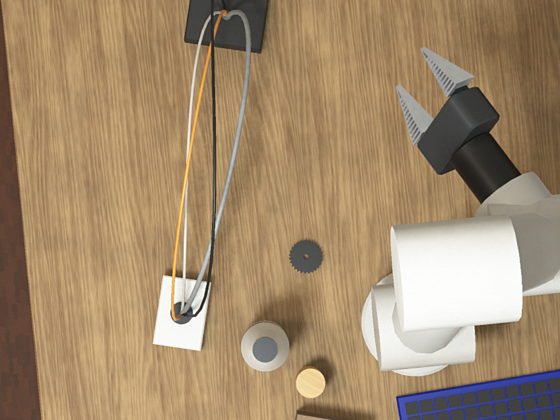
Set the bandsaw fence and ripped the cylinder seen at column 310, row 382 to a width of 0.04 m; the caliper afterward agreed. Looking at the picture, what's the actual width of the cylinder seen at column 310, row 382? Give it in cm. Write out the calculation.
True span ≈ 4.0 cm, as given
There's nothing to calculate: the width is 4.0 cm.
